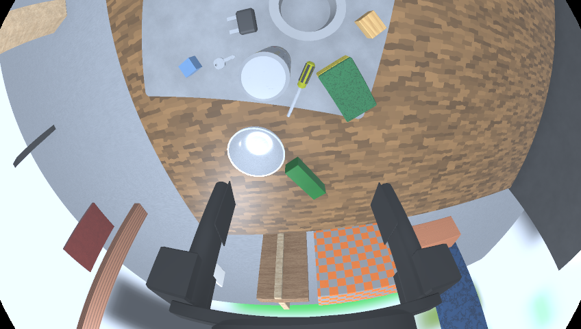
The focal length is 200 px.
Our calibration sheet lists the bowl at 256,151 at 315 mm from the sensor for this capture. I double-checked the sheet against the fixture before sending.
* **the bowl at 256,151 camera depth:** 315 mm
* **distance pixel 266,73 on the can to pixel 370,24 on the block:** 151 mm
